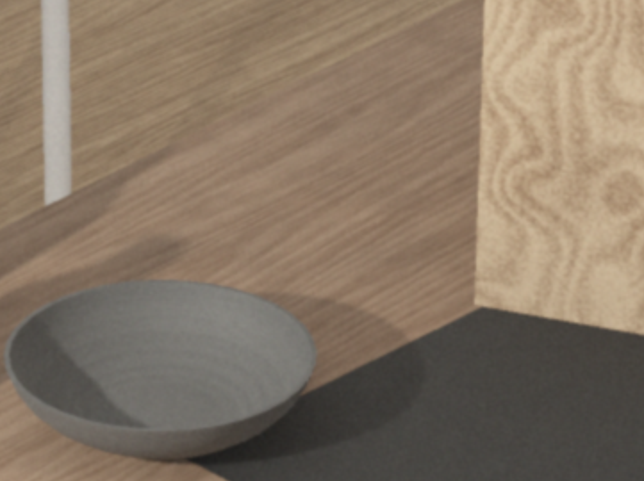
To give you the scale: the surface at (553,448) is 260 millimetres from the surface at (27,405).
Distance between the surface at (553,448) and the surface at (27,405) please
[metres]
0.26 metres.
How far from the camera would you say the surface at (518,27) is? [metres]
2.14 metres.
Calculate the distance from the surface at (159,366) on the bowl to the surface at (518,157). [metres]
0.21 metres.
